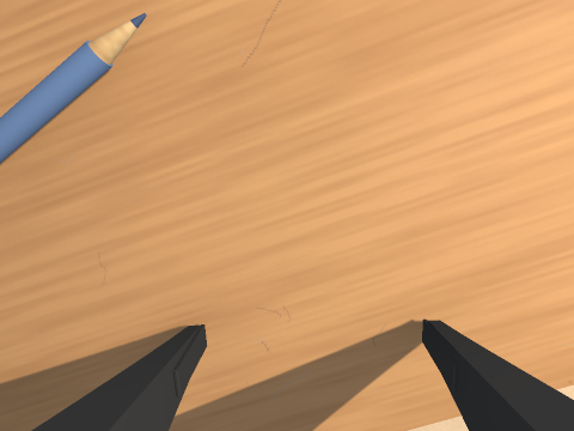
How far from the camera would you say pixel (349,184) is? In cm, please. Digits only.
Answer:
10.7
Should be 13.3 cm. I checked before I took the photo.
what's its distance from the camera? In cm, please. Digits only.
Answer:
13.3
